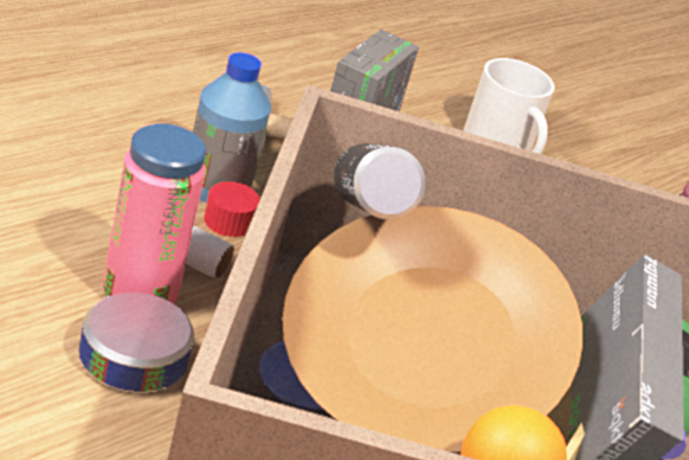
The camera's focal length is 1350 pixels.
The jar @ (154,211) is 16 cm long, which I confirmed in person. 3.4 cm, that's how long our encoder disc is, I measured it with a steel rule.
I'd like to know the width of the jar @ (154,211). 6.9 cm
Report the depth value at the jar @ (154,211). 121.2 cm
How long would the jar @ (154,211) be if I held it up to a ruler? 16 cm
